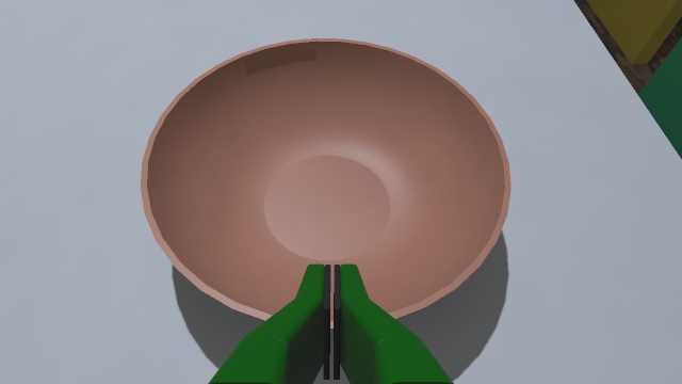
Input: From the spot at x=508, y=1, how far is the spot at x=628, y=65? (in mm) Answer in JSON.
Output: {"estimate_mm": 1692}
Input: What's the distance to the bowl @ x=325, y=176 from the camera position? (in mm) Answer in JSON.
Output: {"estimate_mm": 284}
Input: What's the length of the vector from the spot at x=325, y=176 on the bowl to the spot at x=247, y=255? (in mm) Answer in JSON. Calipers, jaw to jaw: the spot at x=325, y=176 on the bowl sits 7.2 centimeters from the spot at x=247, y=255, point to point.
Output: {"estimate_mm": 72}
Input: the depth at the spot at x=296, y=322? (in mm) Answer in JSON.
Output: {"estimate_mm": 92}
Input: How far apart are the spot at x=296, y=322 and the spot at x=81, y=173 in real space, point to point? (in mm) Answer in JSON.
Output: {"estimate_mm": 250}
